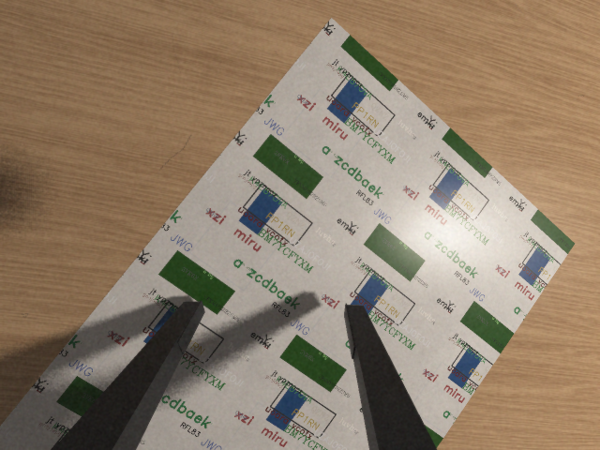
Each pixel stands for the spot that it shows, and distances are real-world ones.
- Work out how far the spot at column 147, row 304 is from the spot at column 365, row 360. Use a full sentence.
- A string stretched from the spot at column 147, row 304 to the spot at column 365, row 360 would measure 4in.
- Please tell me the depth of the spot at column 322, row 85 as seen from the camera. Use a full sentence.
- The distance between the lens and the spot at column 322, row 85 is 5in.
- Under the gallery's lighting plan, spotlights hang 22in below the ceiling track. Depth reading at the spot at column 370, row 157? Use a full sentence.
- In camera coordinates, the spot at column 370, row 157 has a depth of 5in.
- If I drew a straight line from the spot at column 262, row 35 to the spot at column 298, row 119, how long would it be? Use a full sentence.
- The spot at column 262, row 35 and the spot at column 298, row 119 are 2in apart.
